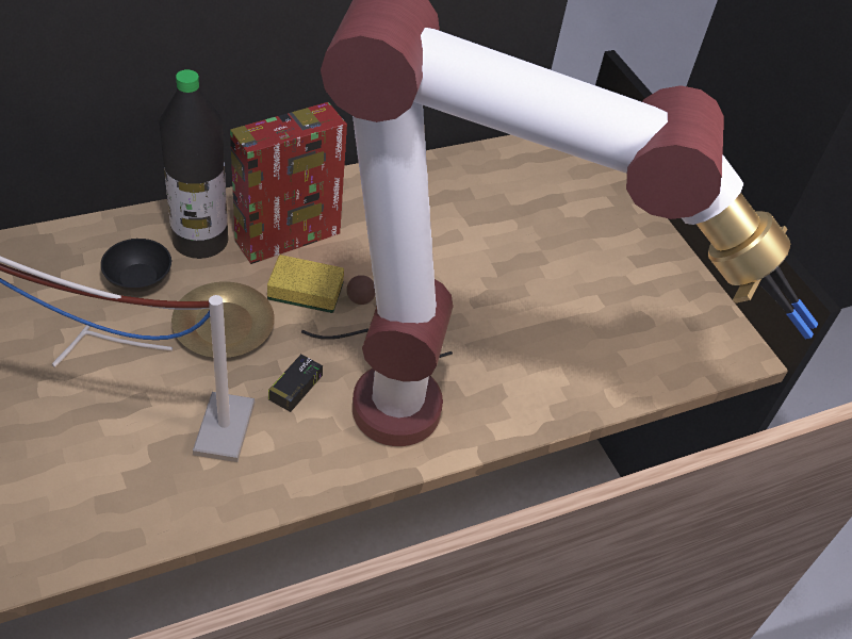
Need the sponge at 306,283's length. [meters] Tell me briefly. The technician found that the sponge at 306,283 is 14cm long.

Along its longest axis, the sponge at 306,283 measures 0.14 metres.

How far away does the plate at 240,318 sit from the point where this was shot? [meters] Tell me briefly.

The plate at 240,318 is at a depth of 1.97 metres.

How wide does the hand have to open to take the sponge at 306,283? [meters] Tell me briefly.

The sponge at 306,283 measures 0.1 metres across.

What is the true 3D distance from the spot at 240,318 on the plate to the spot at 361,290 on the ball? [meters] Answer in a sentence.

The distance from the spot at 240,318 on the plate to the spot at 361,290 on the ball is 0.24 metres.

